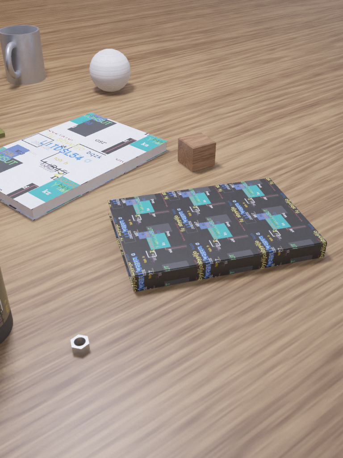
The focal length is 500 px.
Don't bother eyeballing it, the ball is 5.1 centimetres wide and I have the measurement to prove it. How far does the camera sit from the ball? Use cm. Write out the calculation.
Physical size = 5.1 cm (given)
Edges: (89, 70), (130, 70)
Size in pixels = 130 - 89 = 41 px
Distance = focal length · physical size / size in pixels = 500 · 5.1 / 41 = 62.2 cm
